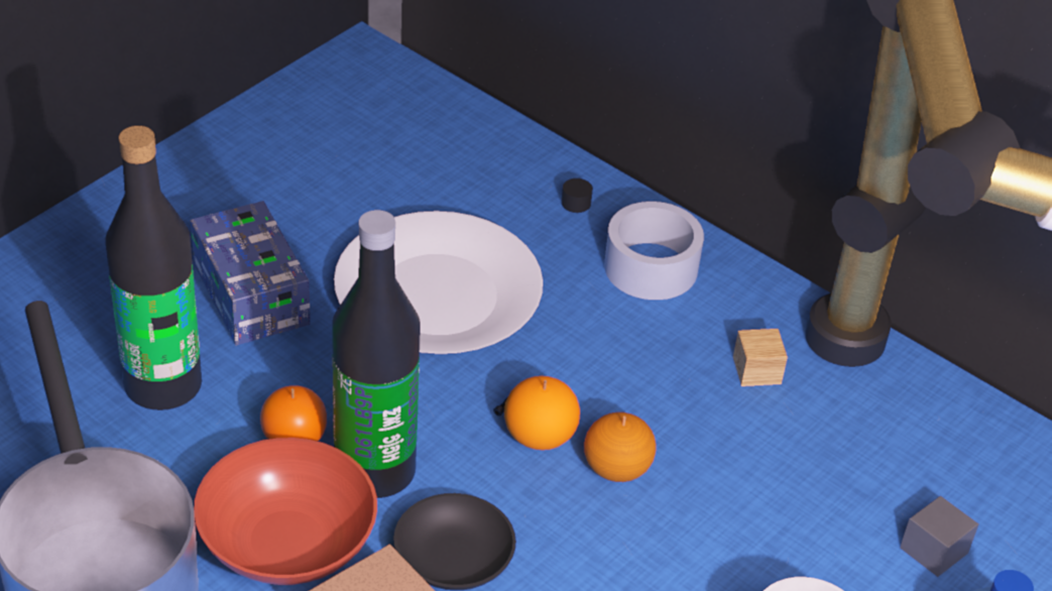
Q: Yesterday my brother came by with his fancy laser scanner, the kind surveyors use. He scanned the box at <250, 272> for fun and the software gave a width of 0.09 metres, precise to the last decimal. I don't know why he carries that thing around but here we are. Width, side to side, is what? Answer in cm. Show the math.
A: Actual size ~ 9.0 cm (given)
There's nothing to calculate: the width is 9.0 cm.
